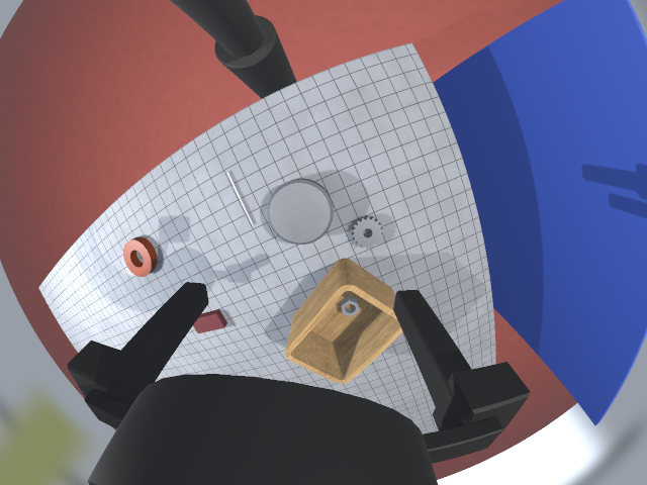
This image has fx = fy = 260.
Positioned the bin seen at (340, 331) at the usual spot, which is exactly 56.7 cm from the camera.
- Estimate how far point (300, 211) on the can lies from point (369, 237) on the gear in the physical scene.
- 14 cm
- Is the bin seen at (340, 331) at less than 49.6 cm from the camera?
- nope
